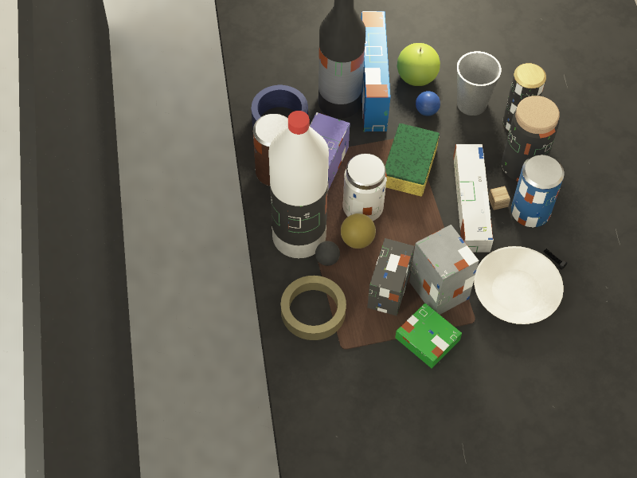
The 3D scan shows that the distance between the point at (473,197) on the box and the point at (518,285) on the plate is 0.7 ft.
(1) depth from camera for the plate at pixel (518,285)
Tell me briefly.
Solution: That's 7.8 ft.
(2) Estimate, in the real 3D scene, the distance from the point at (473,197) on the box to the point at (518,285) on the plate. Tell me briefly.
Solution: 0.7 ft
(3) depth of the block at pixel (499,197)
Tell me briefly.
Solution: The depth is 8 ft.
